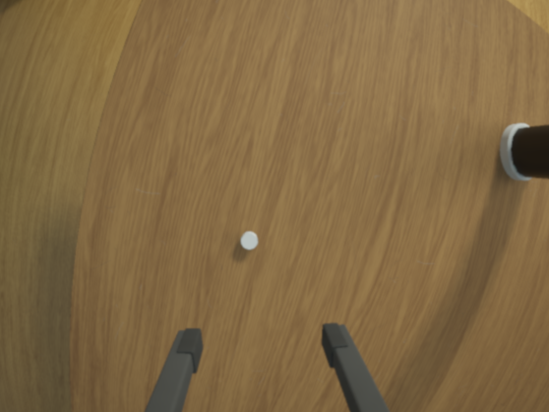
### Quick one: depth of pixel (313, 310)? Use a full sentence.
The camera depth at pixel (313, 310) is 40 centimeters.

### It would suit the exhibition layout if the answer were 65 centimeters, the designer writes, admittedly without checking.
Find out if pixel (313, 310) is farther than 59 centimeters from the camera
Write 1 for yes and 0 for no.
0

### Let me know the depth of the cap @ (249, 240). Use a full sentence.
The range from the camera to the cap @ (249, 240) is 37.1 centimeters.

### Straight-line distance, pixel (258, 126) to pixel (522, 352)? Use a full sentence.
Measured point to point, pixel (258, 126) and pixel (522, 352) are 65 centimeters apart.

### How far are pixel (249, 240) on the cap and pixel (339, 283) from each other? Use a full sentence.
Taking depth into account, pixel (249, 240) on the cap and pixel (339, 283) are 13.2 centimeters apart.

